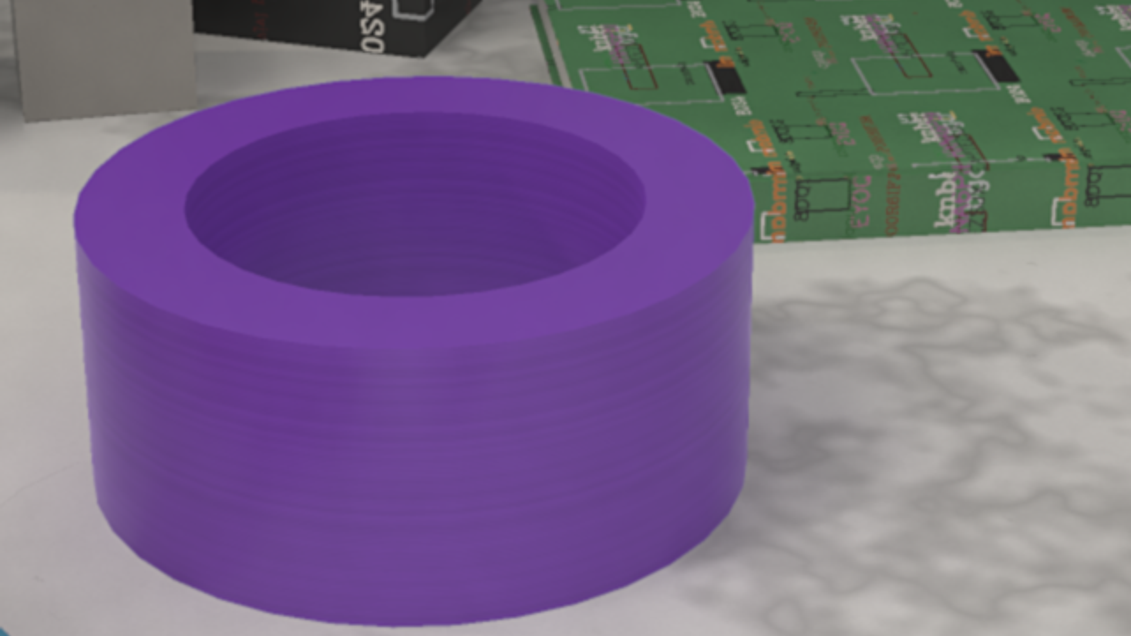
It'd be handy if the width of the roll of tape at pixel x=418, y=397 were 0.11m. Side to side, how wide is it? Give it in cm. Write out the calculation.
Depth ≈ 46.6 cm
Endpoints: (83, 351), (749, 351)
Size in pixels = 749 - 83 = 666 px
Focal length ≈ 2880 px
Physical size = depth · size in pixels / focal length = 46.6 · 666 / 2880 = 10.8 cm
